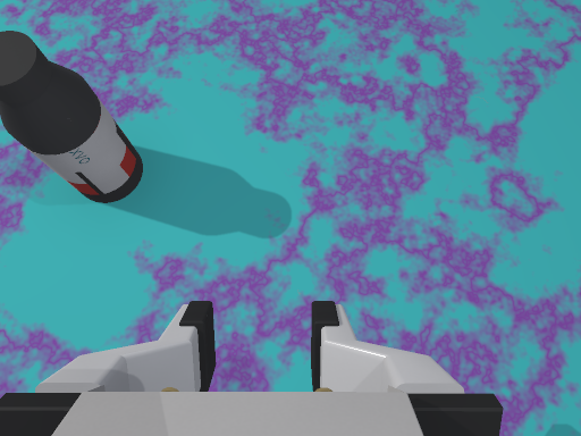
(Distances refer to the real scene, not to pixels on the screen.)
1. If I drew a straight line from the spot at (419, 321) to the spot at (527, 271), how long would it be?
A straight line from the spot at (419, 321) to the spot at (527, 271) would be 78 millimeters long.
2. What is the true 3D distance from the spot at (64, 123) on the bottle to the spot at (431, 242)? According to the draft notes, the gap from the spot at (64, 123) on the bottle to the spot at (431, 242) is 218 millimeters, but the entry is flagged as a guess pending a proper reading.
Taking depth into account, the spot at (64, 123) on the bottle and the spot at (431, 242) are 226 millimeters apart.
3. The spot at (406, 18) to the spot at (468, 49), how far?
As the crow flies, the spot at (406, 18) to the spot at (468, 49) is 54 millimeters.
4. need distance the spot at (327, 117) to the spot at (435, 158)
The 3D distance between the spot at (327, 117) and the spot at (435, 158) comes to 82 millimeters.
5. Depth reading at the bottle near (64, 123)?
The bottle near (64, 123) sits 222 millimeters from the camera.
